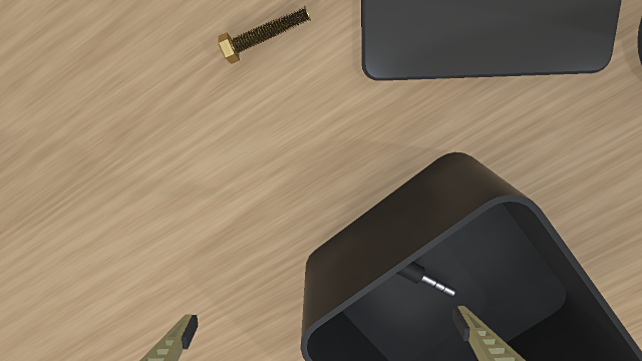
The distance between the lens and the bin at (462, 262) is 30.8 centimetres.
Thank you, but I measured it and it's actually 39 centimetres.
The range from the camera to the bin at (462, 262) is 39 centimetres.
